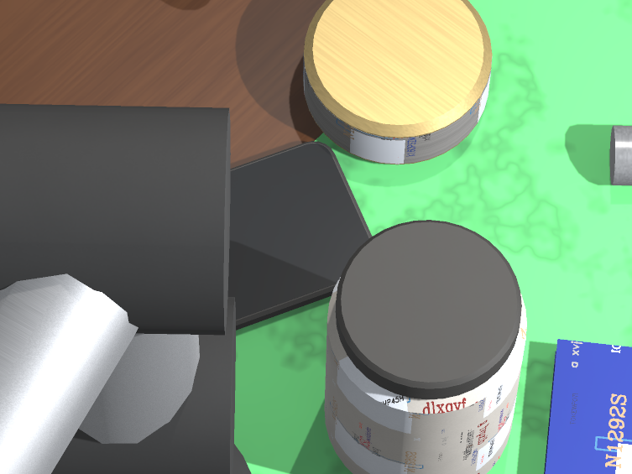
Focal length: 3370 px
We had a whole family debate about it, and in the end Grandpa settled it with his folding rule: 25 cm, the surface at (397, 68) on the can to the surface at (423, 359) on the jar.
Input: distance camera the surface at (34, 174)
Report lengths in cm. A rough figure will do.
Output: 141 cm
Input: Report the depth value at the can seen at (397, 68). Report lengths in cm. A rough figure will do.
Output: 189 cm
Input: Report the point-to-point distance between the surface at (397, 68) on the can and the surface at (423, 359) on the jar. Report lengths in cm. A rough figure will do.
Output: 25 cm
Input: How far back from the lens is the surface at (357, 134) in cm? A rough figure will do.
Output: 188 cm
